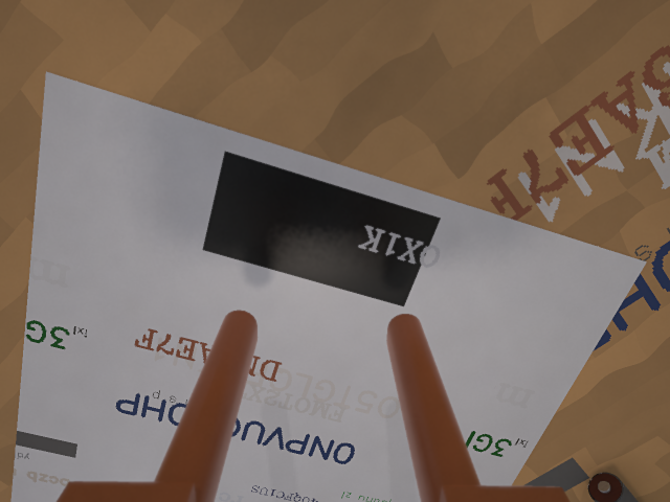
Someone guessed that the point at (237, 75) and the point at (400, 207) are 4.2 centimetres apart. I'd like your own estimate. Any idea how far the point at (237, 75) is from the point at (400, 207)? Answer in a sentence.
As the crow flies, the point at (237, 75) to the point at (400, 207) is 6.7 centimetres.
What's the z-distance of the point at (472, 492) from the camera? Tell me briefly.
The point at (472, 492) sits 7.1 centimetres from the camera.
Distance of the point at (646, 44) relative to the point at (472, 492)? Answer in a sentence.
Measured in 3D, the distance from the point at (472, 492) to the point at (646, 44) is 13.9 centimetres.
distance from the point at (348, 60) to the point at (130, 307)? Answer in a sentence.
In the real scene, the point at (348, 60) and the point at (130, 307) are separated by 11.6 centimetres, point to point.
